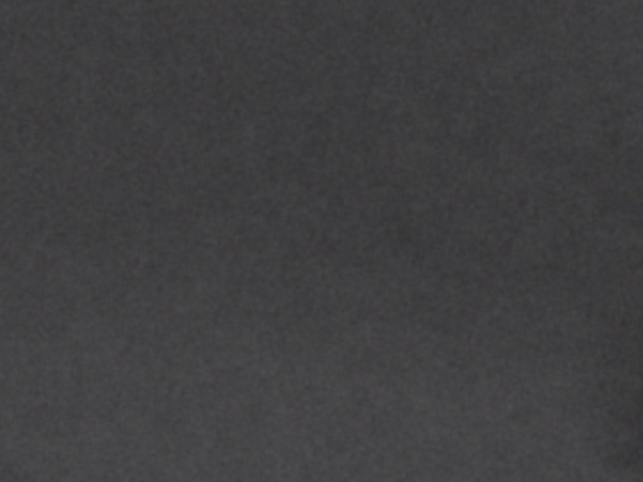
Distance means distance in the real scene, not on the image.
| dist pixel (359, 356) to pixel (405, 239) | 1.6 centimeters |
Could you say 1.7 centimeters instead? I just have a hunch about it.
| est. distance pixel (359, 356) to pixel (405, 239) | 1.6 centimeters |
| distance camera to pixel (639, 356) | 10.7 centimeters |
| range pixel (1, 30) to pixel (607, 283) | 6.1 centimeters |
